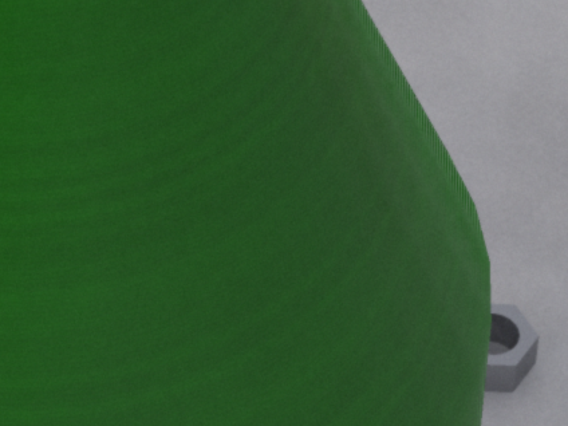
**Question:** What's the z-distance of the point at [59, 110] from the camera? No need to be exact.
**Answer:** 0.22 meters

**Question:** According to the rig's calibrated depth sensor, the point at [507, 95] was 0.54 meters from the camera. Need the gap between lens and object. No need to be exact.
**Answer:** 0.54 meters

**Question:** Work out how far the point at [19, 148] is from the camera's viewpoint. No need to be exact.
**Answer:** 0.22 meters

